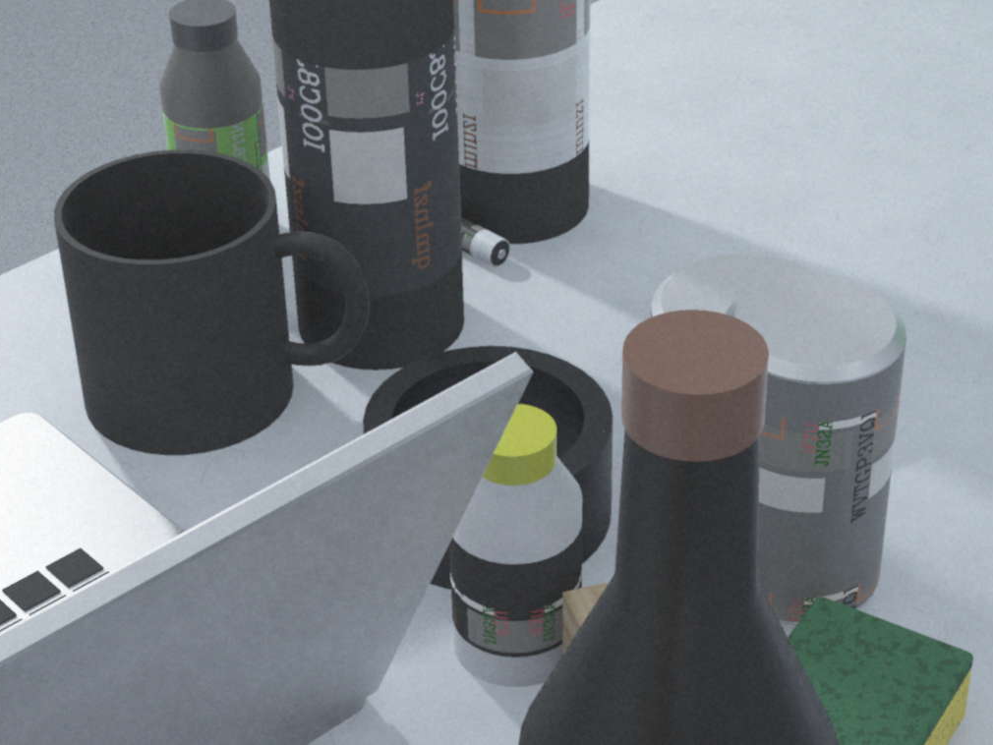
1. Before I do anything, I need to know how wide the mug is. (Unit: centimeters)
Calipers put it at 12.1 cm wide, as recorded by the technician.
12.1
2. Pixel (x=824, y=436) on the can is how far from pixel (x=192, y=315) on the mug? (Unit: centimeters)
26.8
